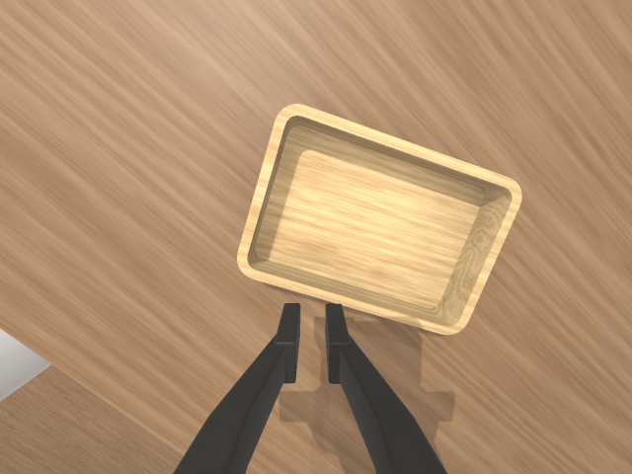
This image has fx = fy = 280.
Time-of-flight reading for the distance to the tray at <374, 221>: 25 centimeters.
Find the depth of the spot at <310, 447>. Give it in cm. around 29.6 centimeters
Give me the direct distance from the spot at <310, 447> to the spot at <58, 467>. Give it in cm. around 199.1 centimeters
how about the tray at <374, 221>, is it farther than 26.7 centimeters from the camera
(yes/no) no
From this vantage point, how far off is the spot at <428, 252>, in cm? around 25.7 centimeters
